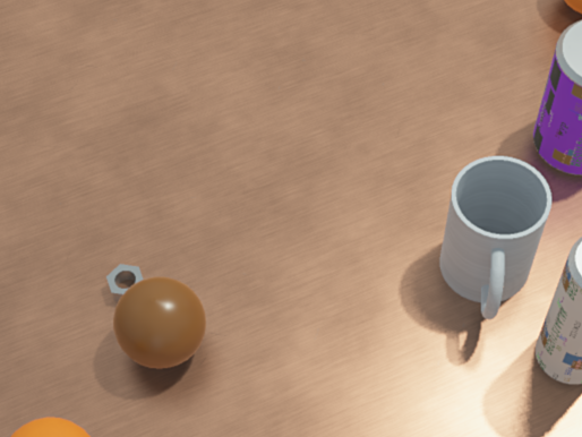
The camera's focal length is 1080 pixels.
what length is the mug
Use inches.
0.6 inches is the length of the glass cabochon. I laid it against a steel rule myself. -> 4.4 inches.
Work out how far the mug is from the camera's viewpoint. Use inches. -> 33.2 inches.
